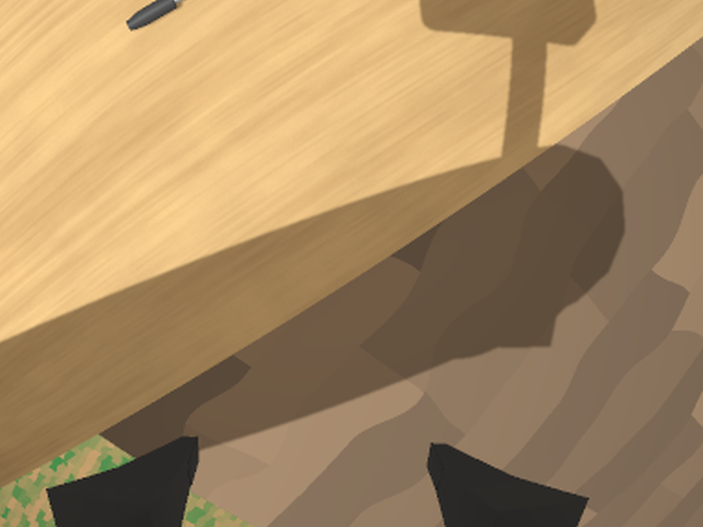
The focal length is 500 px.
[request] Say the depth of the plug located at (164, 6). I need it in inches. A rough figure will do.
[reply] It's roughly 7 inches from the lens.
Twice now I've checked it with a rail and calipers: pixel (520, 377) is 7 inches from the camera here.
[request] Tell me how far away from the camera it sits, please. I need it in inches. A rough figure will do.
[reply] It's 7 inches away.
